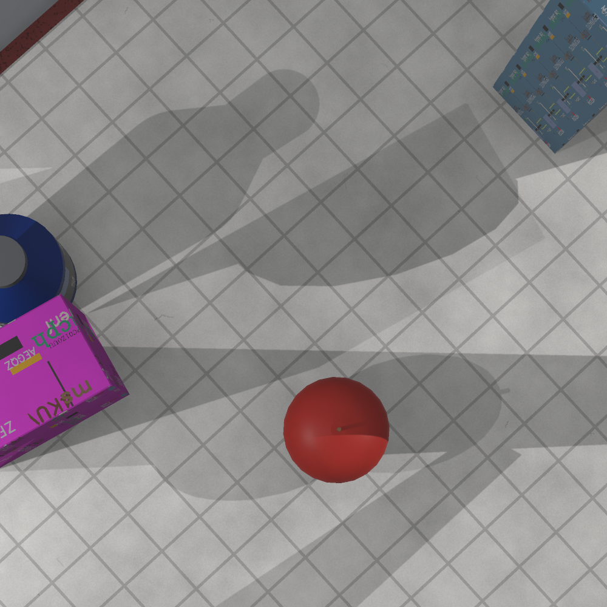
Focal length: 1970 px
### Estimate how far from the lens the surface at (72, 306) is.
Roughly 1178 millimeters

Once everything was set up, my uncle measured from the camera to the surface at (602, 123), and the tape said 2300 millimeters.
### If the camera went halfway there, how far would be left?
1150 millimeters

